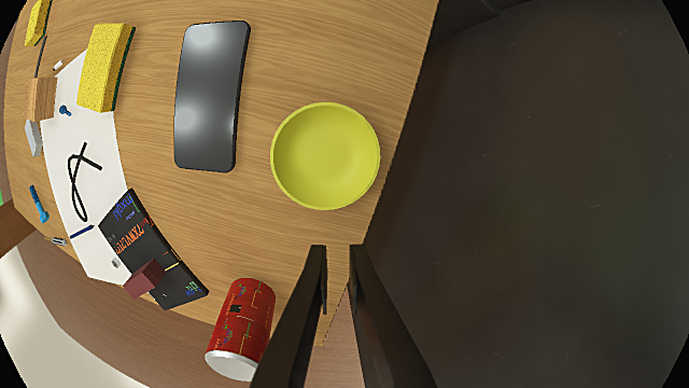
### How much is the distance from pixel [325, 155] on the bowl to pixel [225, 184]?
113 mm

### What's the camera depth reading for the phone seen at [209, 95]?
184 mm

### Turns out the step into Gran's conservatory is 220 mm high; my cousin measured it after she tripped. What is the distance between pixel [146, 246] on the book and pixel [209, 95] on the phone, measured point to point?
223 mm

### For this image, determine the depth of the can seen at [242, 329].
194 mm

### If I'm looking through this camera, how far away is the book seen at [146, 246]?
230 mm

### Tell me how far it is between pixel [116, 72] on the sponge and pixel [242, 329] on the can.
327 mm

